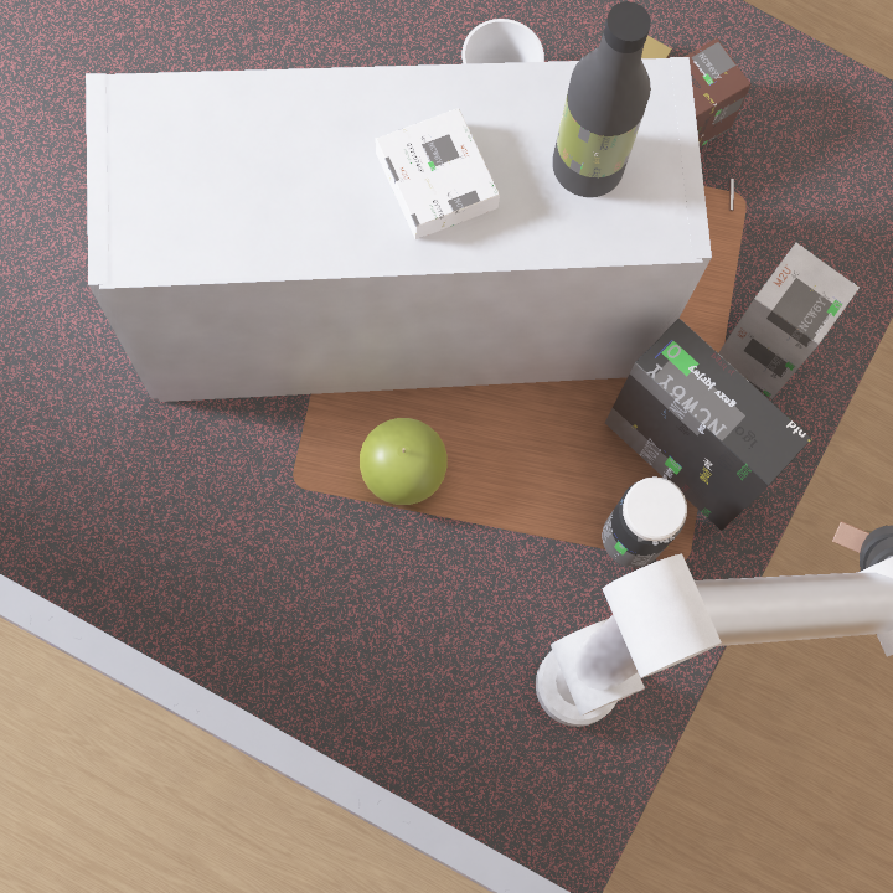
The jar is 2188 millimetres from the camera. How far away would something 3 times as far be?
6564 millimetres
